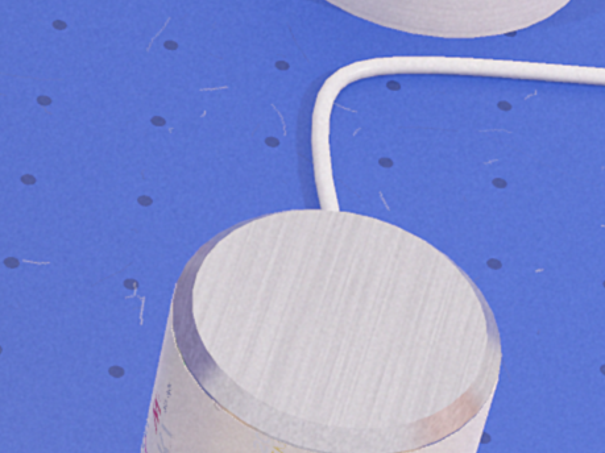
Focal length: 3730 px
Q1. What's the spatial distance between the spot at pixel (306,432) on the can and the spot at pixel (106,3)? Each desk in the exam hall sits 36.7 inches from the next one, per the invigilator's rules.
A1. 10.9 inches

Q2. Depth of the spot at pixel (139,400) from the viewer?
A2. 37.2 inches

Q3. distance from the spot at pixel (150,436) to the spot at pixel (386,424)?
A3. 2.6 inches

